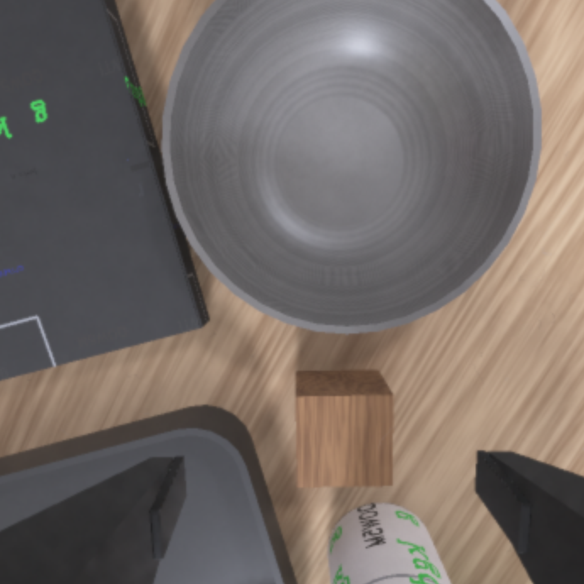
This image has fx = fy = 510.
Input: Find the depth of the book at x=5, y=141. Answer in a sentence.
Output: It's 8.6 inches away.
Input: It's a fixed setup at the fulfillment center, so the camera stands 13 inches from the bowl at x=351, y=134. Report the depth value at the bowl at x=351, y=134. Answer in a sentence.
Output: You said it's 13 inches.
